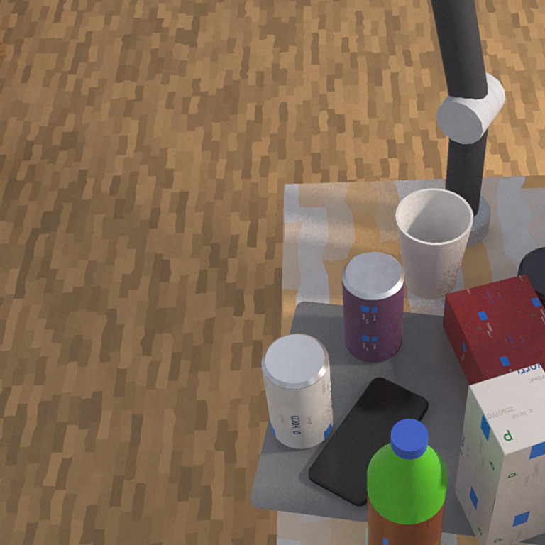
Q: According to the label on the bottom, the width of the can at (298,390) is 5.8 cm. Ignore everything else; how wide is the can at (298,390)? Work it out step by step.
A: True span = 5.8 cm (given)
Answer: 5.8 cm
